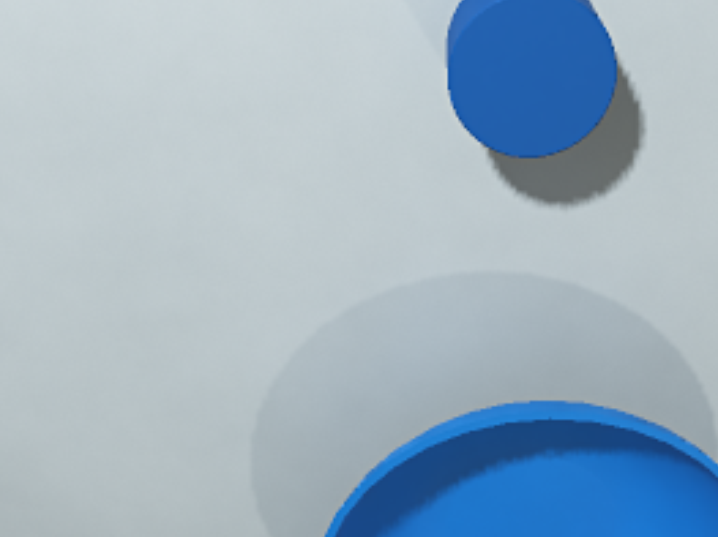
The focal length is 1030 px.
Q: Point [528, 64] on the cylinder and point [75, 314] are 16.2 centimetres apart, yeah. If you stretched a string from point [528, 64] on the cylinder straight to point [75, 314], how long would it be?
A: The distance from point [528, 64] on the cylinder to point [75, 314] is 16.2 centimetres.
